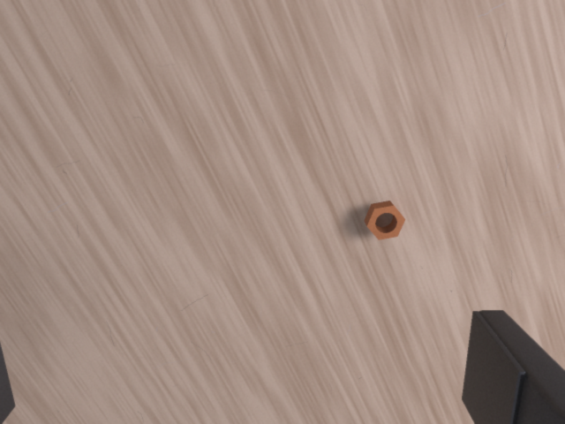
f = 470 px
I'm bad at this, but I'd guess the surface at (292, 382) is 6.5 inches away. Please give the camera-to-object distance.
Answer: 8.2 inches
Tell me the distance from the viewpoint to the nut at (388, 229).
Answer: 7.1 inches
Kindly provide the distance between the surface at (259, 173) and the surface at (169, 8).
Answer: 2.6 inches
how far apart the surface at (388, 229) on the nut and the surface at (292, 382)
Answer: 3.3 inches
